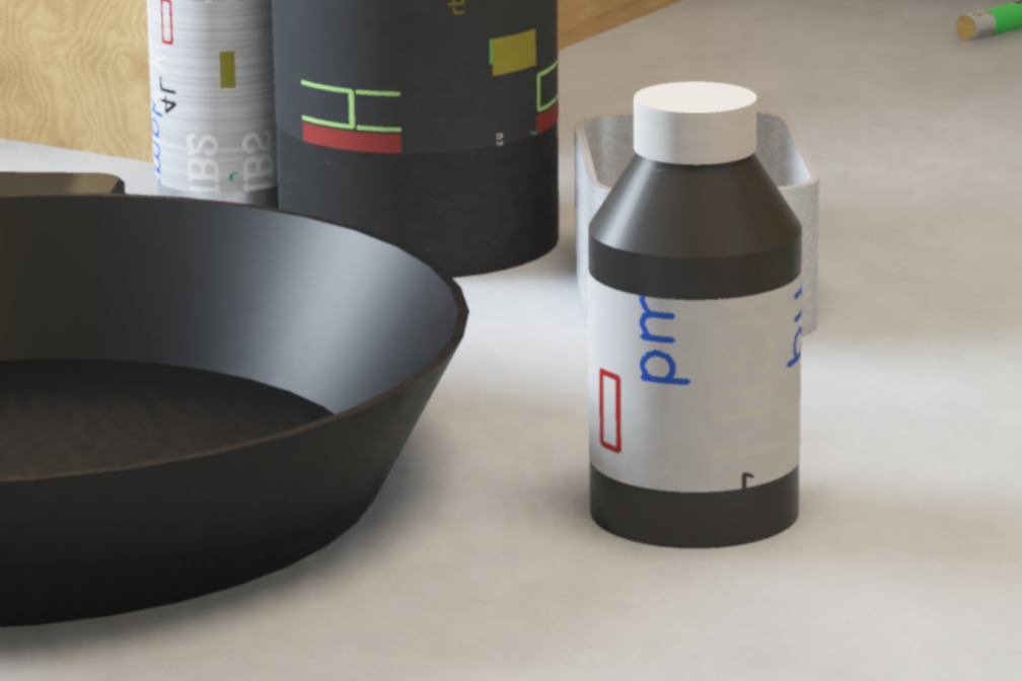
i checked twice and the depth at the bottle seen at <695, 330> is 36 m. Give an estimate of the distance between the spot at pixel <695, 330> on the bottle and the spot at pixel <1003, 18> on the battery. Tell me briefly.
That's roughly 21.9 in.
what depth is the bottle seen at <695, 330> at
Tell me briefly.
That 36 m doesn't fit this picture. I'd estimate 35.9 in.
